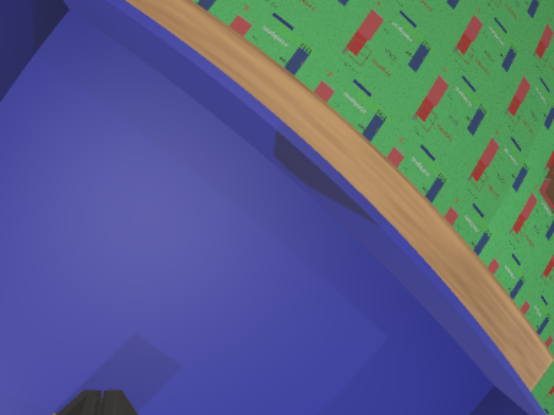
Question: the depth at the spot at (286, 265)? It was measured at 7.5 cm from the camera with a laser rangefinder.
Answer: 7.5 cm

